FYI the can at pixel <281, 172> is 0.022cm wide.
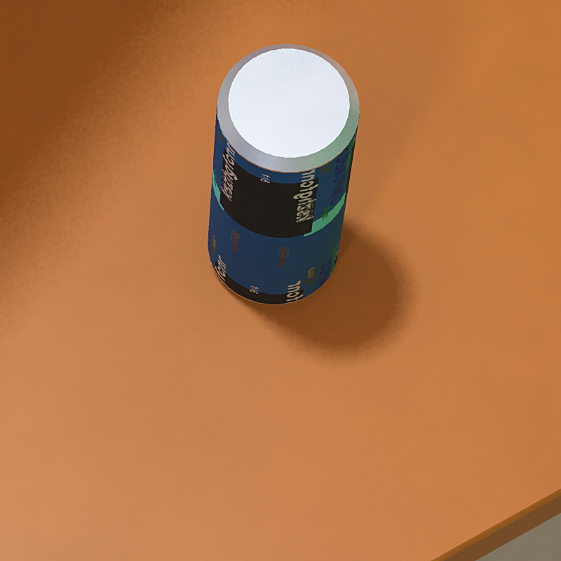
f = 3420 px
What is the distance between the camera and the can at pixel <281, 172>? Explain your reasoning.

0.022cm can't be right, so I'll go by the picture.
Physical size ≈ 5.2 cm
Opposite edges: (213, 164), (348, 184)
Size in the image = √((348 - 213)² + (184 - 164)²) = 136 px
Distance = focal length · physical size / size in the image = 3420 · 5.2 / 136 = 130.8 cm
